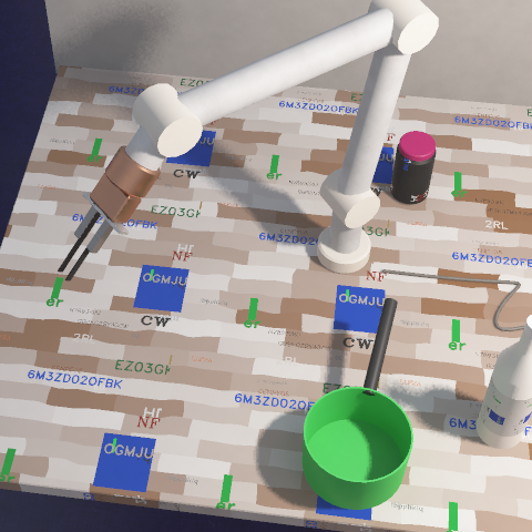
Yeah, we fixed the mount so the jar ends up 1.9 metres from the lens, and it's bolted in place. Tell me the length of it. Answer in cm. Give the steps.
Distance from the camera ≈ 190.0 cm, as given
Edge pixels: (405, 203), (420, 132)
Size in pixels = √((420 - 405)² + (203 - 132)²) = 73 px
Focal length ≈ 1160 px
True size = distance from the camera × size in pixels / focal length = 190.0 × 73 / 1160 = 12.0 cm
